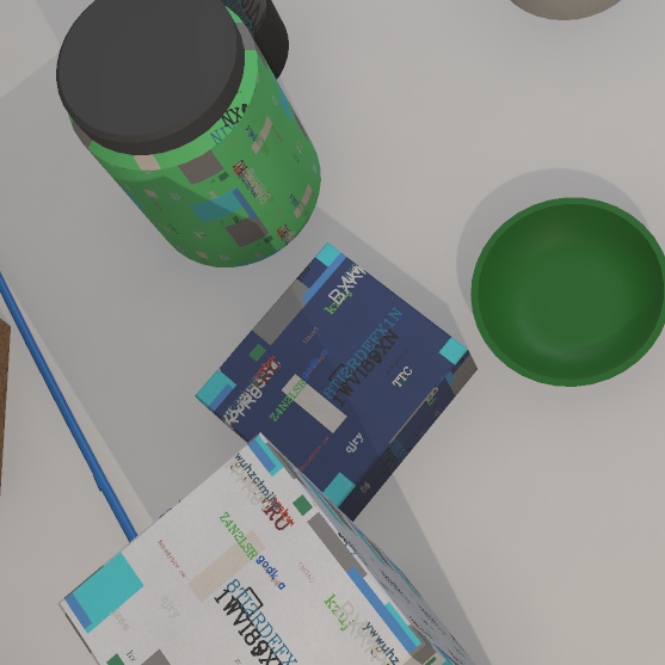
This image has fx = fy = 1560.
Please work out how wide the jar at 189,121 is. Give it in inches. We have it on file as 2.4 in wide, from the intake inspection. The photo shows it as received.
2.4 in

